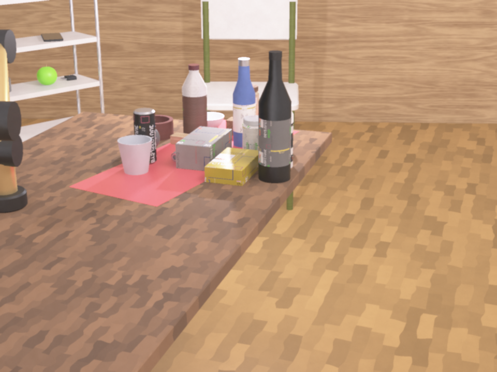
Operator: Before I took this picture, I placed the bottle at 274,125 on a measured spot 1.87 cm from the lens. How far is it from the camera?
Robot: Roughly 1.87 m. The 1.87 cm figure must have the wrong number or unit.
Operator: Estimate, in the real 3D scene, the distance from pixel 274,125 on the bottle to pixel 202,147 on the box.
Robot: 0.21 m
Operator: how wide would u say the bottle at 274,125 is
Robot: 0.07 m
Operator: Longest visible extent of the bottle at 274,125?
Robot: 0.31 m
